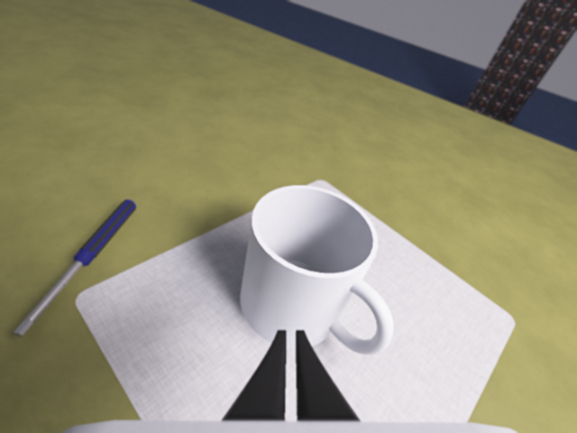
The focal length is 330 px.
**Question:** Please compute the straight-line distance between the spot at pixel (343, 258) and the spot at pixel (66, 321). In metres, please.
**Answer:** 0.208 m

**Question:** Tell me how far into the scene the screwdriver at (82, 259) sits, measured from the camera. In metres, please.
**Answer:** 0.255 m

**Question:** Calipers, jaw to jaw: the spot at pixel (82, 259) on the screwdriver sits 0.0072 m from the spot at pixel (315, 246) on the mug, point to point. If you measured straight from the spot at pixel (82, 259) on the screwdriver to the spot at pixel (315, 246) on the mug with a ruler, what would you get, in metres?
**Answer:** 0.0072 m can't be right. It looks like about 0.187 m.

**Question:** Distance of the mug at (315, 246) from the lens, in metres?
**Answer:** 0.285 m

